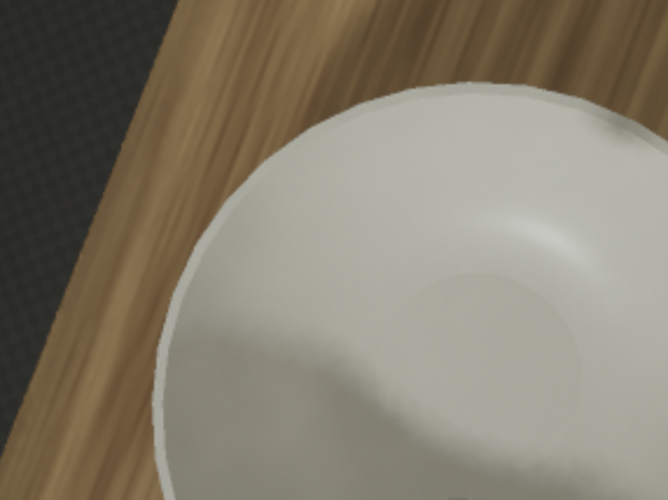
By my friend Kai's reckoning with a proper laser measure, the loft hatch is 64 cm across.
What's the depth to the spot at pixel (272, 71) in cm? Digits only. 24.2
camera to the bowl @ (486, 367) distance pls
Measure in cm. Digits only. 21.7
